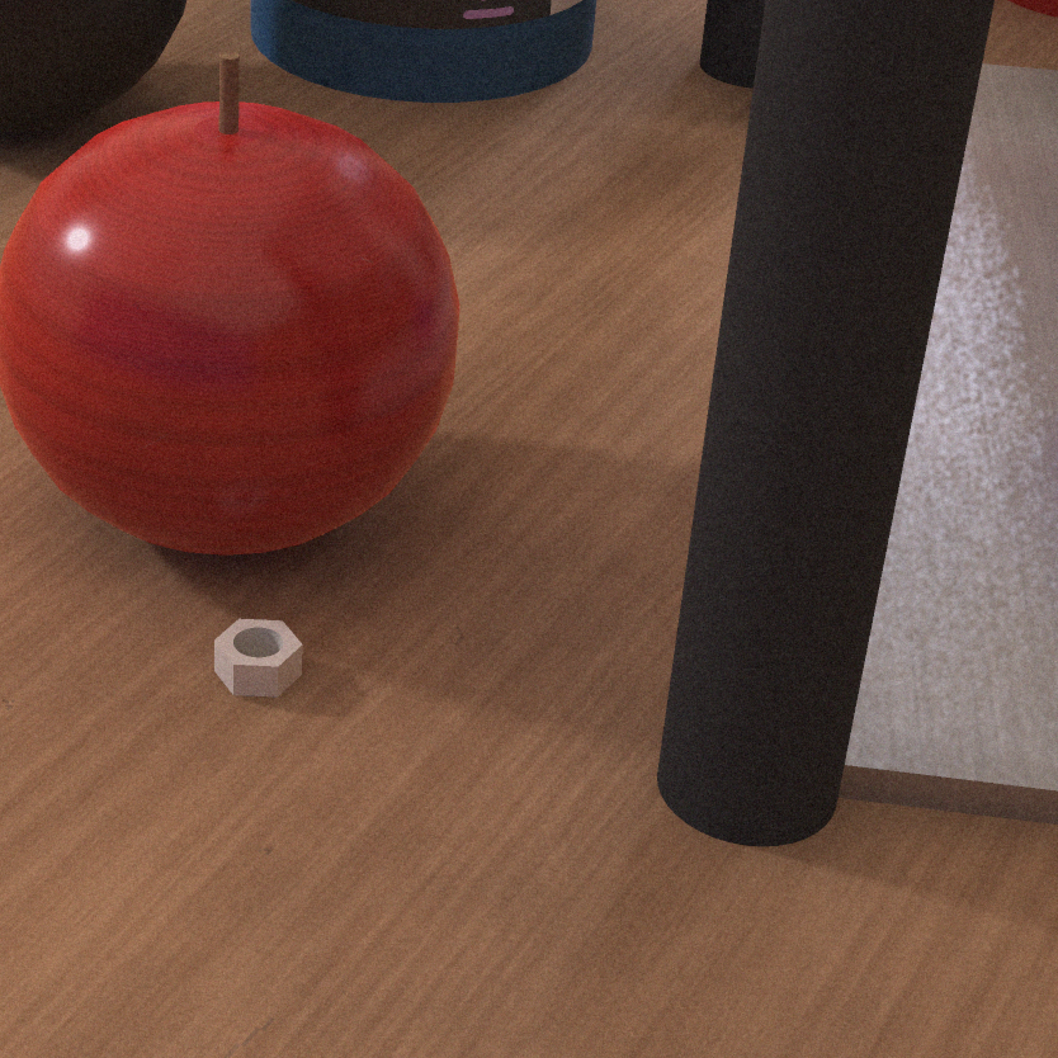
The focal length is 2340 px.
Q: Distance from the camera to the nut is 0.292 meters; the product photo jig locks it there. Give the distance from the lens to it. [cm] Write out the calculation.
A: Distance from the camera ≈ 29.2 cm (as stated)
Answer: 29.2 cm
